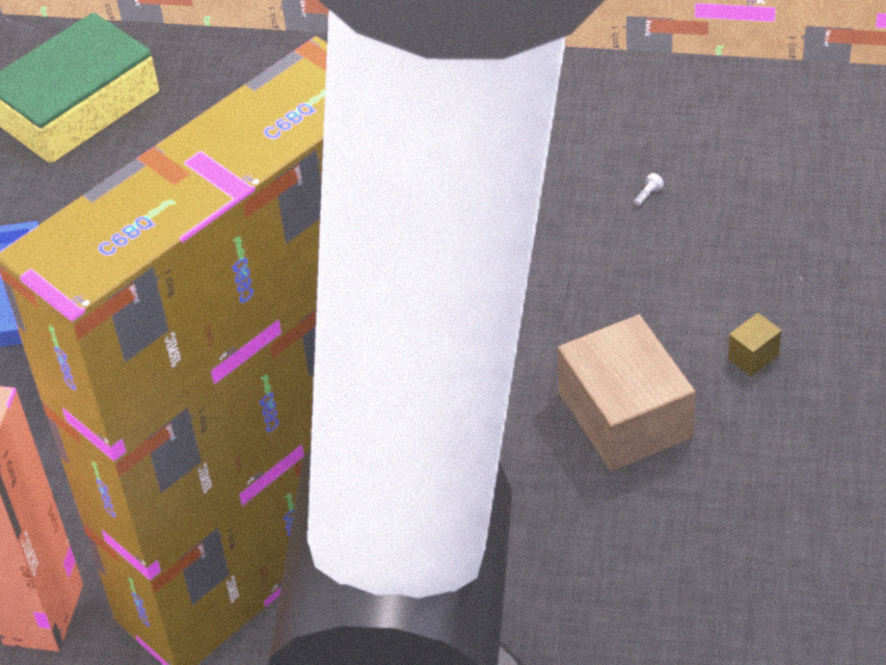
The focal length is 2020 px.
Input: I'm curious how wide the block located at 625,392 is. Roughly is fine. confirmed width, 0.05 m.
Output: 0.05 m
